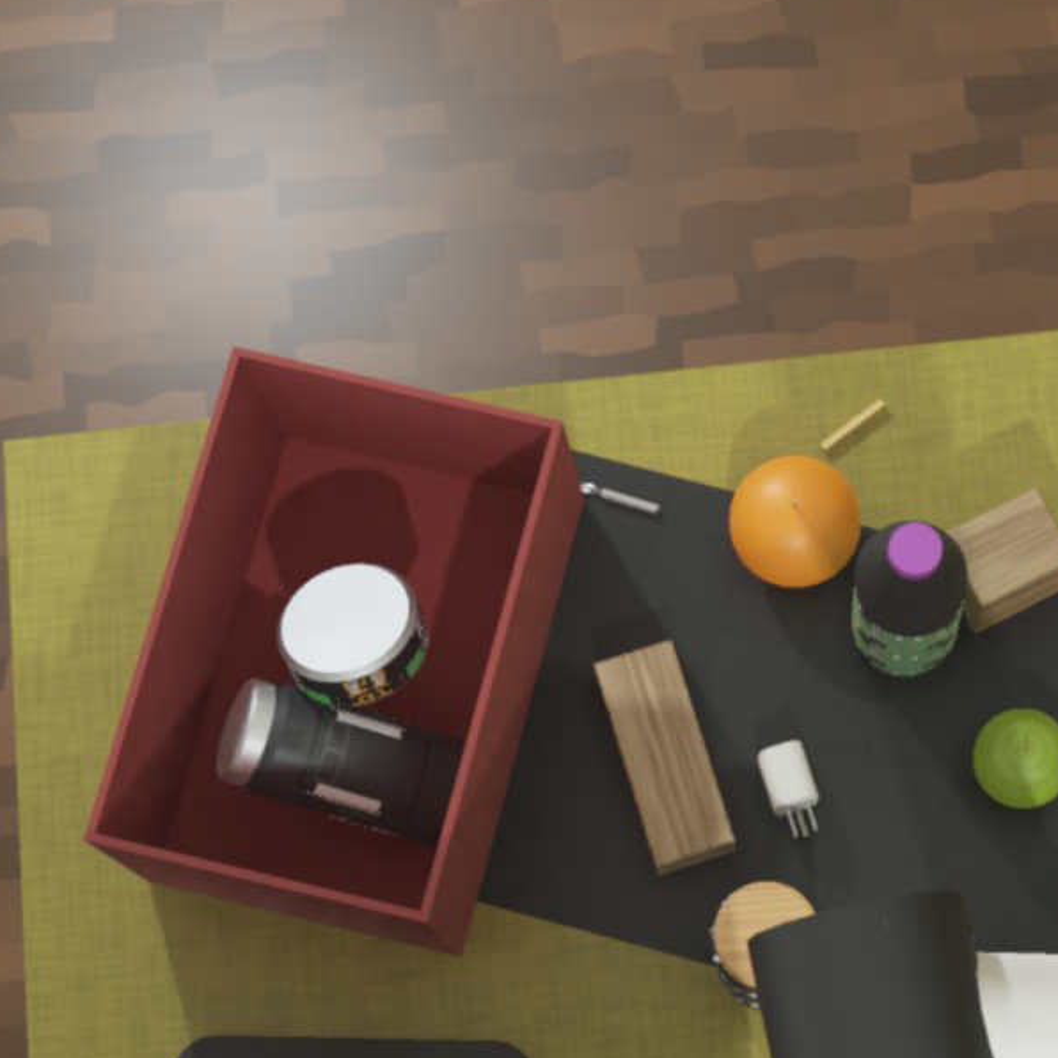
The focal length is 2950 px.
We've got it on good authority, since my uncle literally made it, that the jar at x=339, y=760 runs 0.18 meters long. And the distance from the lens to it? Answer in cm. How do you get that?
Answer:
Real size ~ 18.0 cm (from the question)
Edges: (226, 726), (451, 792)
Apparent size = sqrt((451 - 226)**2 + (792 - 726)**2) = 234 px
Distance = focal length * real size / apparent size = 2950 * 18.0 / 234 = 226.9 cm
